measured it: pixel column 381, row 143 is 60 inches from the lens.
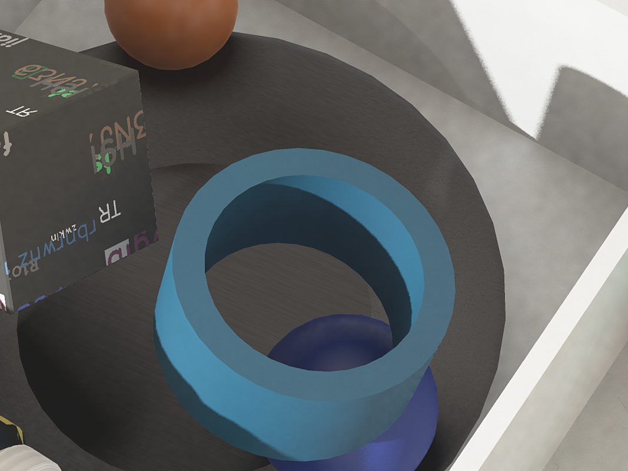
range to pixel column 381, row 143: 60 inches
